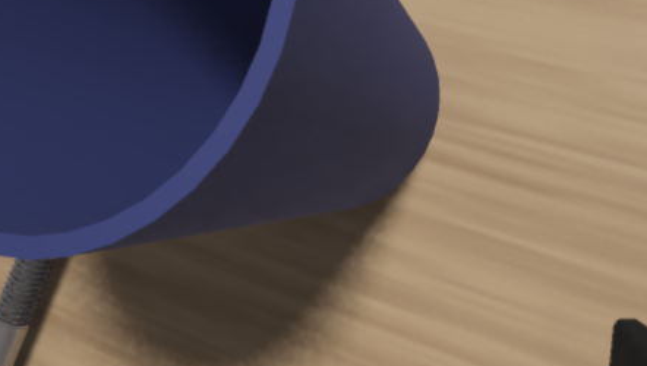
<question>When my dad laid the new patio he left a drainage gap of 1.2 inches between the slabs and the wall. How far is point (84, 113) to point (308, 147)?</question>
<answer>2.3 inches.</answer>
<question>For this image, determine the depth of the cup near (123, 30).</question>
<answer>6.7 inches.</answer>
